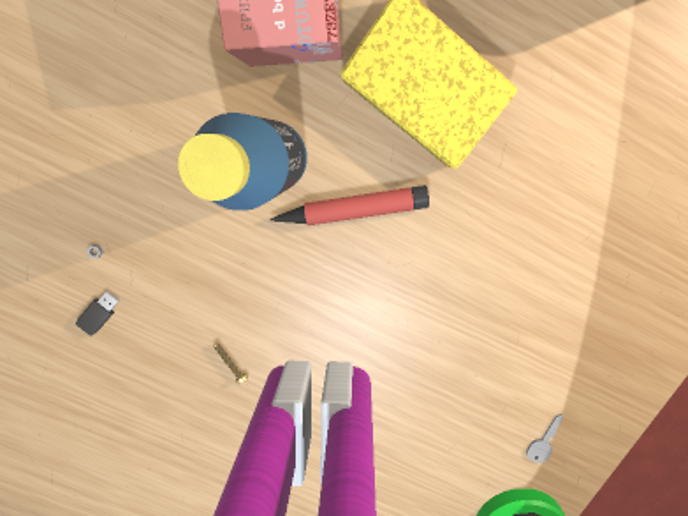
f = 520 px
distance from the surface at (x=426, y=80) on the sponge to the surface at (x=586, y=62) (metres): 0.126
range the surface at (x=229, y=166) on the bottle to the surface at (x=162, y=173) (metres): 0.194
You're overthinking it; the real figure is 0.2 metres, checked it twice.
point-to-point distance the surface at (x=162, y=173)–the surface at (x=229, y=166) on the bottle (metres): 0.2
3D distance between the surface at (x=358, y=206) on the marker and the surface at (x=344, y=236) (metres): 0.035
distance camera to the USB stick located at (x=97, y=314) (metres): 0.452
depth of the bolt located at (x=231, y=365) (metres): 0.458
